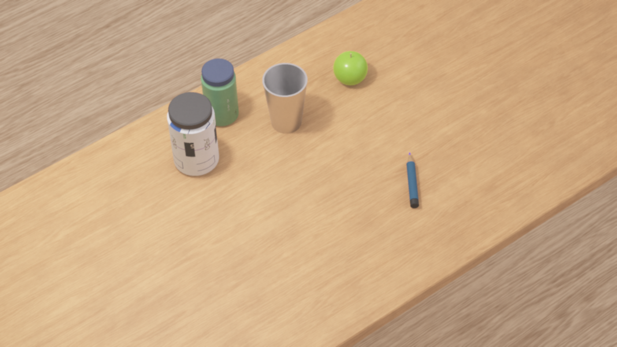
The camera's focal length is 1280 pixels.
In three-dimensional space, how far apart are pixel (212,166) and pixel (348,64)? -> 31 centimetres.
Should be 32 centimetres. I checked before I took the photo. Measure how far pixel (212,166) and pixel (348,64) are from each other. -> 32 centimetres.
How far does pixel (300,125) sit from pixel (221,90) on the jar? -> 17 centimetres.
